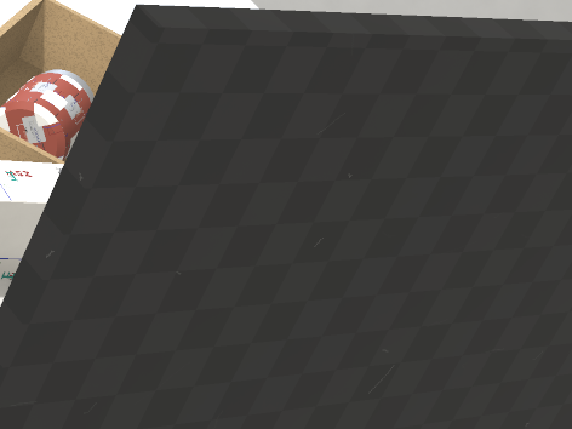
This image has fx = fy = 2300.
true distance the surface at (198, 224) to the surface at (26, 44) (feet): 4
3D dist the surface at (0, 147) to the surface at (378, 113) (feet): 3
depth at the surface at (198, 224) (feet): 4
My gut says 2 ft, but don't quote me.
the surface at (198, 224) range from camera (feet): 4
